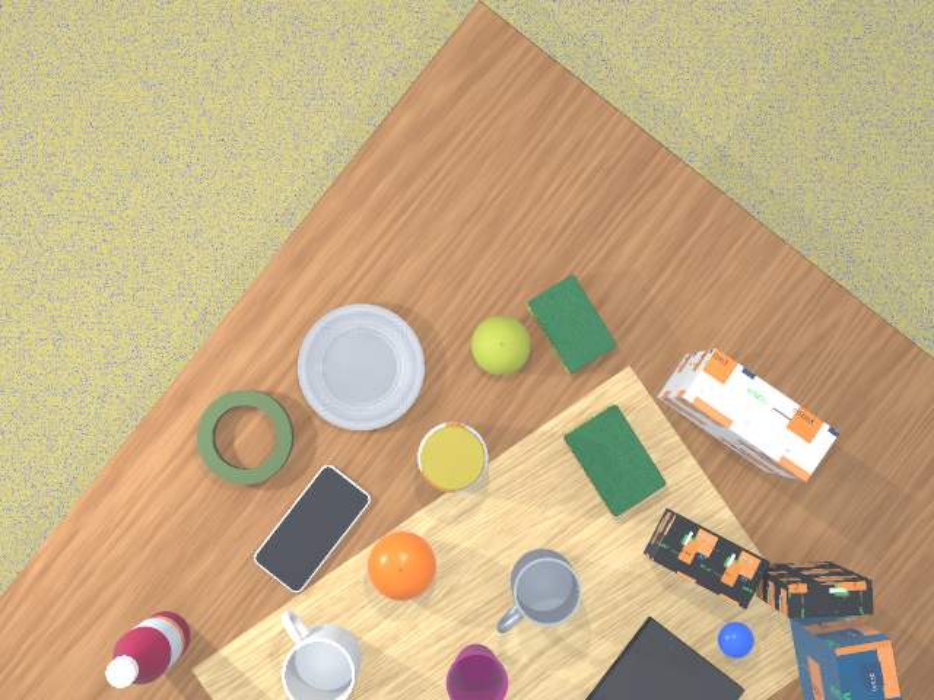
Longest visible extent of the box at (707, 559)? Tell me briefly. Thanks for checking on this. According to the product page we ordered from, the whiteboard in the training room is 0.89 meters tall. close to 0.13 meters
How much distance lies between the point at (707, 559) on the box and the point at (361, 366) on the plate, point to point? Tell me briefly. Somewhere around 0.46 meters.
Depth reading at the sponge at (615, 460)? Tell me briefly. 1.72 meters from the camera.
